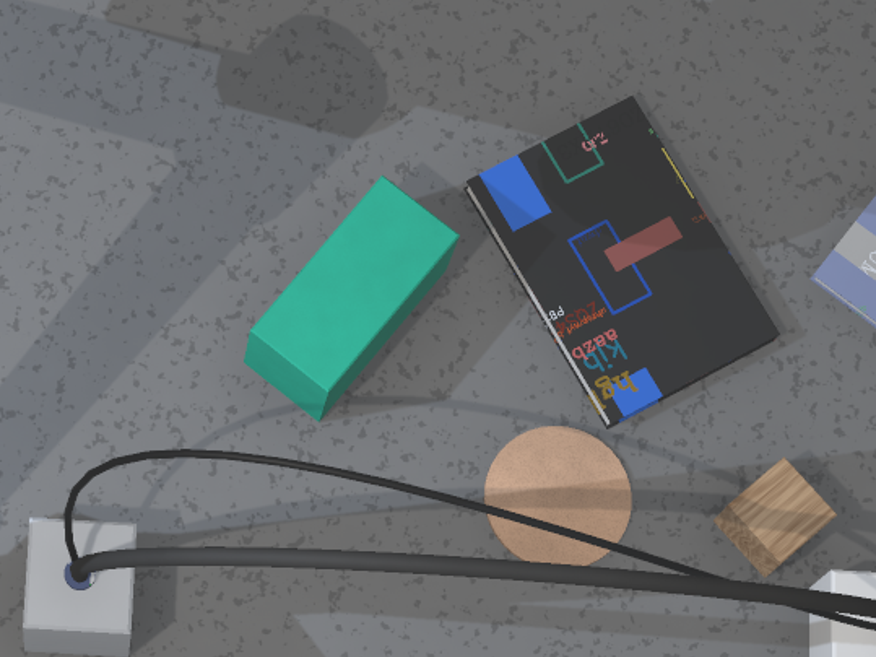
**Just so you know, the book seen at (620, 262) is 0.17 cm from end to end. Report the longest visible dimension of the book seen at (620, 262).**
That 0.17 cm doesn't fit this picture. I'd estimate 0.17 metres.

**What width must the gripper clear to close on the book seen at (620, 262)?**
0.12 metres

